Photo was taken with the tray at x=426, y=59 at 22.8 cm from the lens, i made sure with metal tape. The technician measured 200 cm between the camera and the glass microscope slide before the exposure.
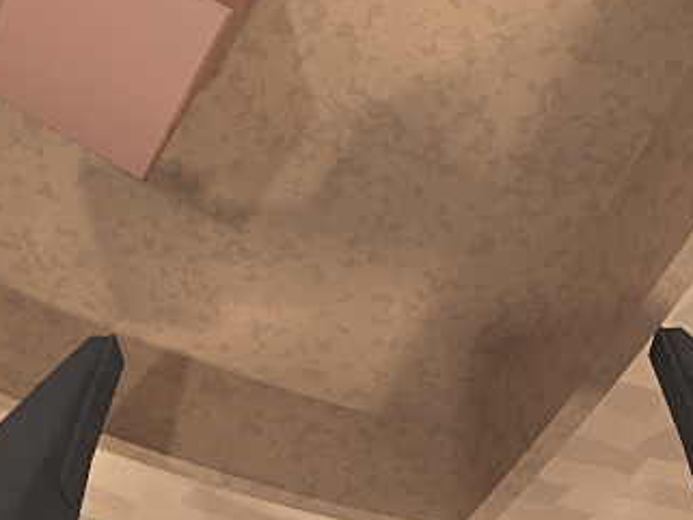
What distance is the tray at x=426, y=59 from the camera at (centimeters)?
22.8 cm

